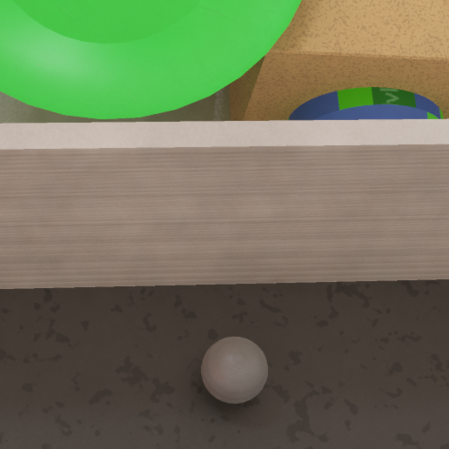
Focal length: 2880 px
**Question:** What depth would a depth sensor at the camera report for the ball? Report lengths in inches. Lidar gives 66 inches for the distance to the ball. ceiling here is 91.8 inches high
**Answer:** 66 inches

